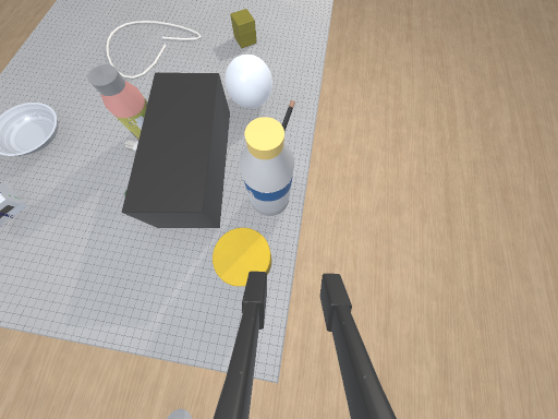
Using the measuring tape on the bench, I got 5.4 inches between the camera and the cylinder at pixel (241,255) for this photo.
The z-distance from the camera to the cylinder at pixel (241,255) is 5.4 inches.
